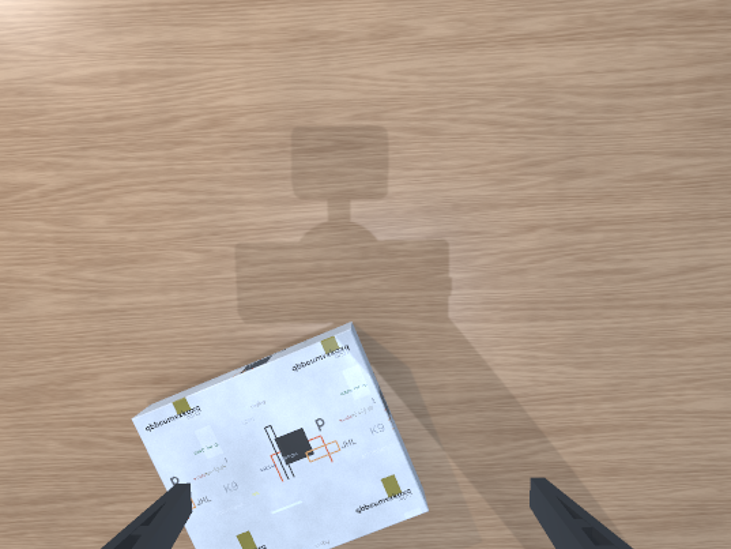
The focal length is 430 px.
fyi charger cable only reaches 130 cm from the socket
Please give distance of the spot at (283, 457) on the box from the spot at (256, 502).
Approximately 3.8 cm.
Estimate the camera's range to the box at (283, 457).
Approximately 28.6 cm.
